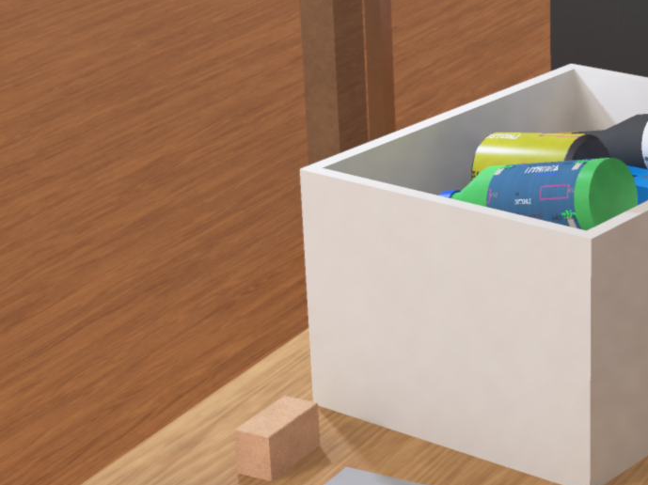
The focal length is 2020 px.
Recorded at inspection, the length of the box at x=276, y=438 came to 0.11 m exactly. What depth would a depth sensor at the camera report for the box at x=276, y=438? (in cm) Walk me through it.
True size = 11.0 cm (given)
Opposite edges: (237, 466), (317, 411)
Apparent size = √((317 - 237)² + (466 - 411)²) = 97 px
Distance from the camera = focal length · true size / apparent size = 2020 · 11.0 / 97 = 229.1 cm
